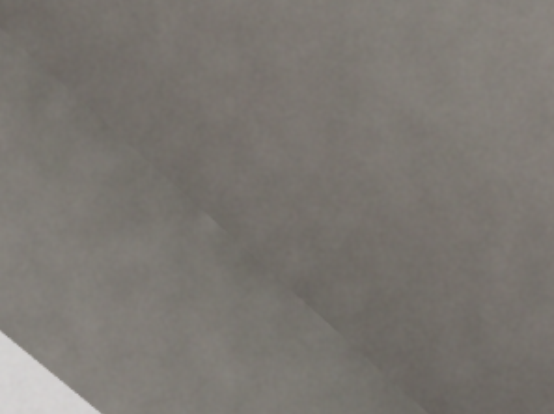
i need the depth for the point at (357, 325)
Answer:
roughly 7 inches
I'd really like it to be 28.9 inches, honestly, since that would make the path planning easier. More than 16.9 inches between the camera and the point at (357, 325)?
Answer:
no
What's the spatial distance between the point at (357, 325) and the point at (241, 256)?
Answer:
roughly 1 inch
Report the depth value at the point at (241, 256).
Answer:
roughly 6.6 inches
